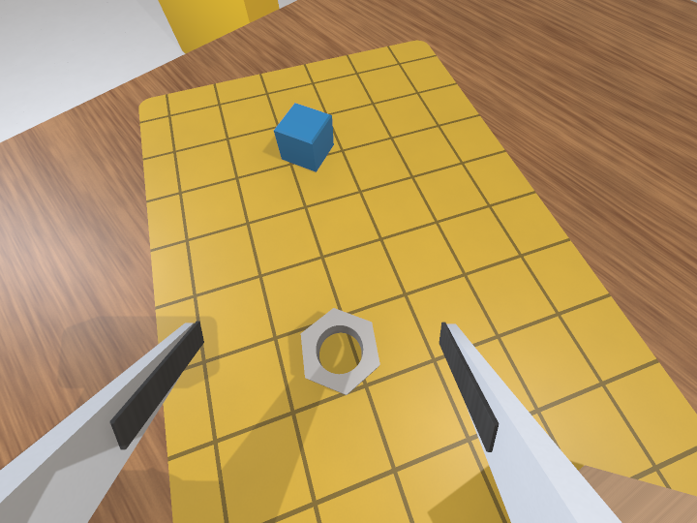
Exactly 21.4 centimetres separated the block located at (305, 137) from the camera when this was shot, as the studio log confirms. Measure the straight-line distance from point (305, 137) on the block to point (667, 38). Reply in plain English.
From point (305, 137) on the block to point (667, 38) it is 39.6 centimetres.
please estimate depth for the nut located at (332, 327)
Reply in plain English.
Relative to the camera, the nut located at (332, 327) sits at a depth of 17.2 centimetres.
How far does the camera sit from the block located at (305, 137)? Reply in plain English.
The block located at (305, 137) sits 21.4 centimetres from the camera.
